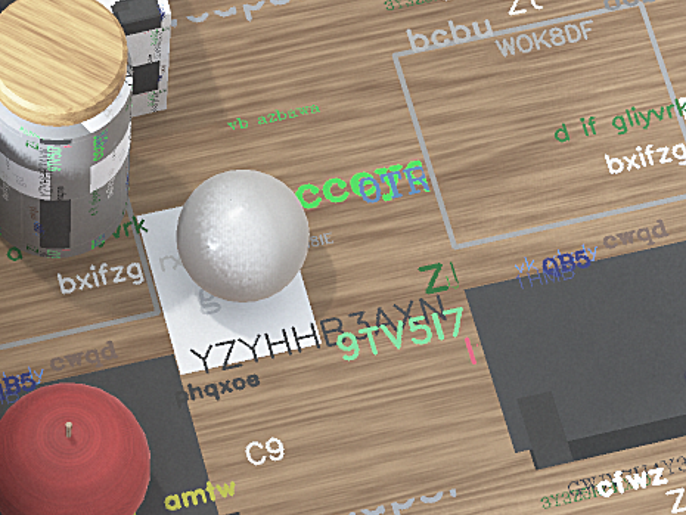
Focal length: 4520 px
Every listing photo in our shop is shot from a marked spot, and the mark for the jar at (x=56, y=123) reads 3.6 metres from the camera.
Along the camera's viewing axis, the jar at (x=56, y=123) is 3.6 metres out.
